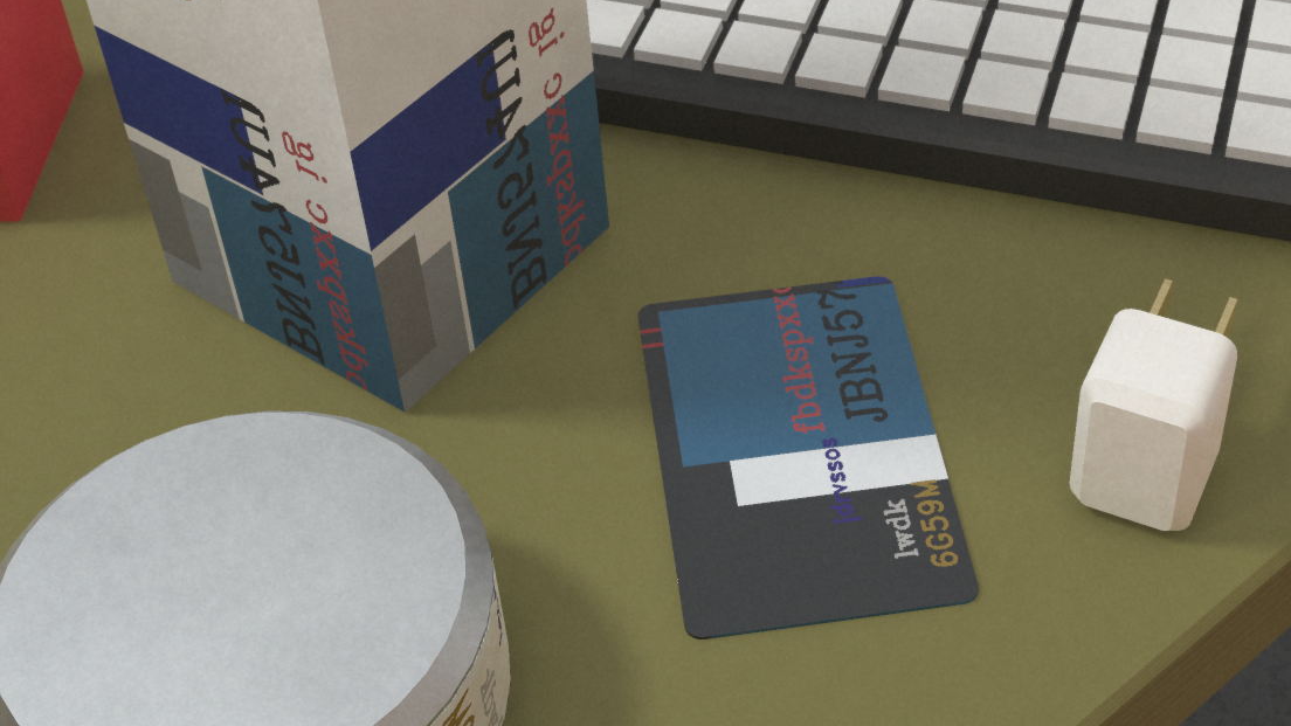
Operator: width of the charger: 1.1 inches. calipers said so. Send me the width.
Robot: 1.1 inches
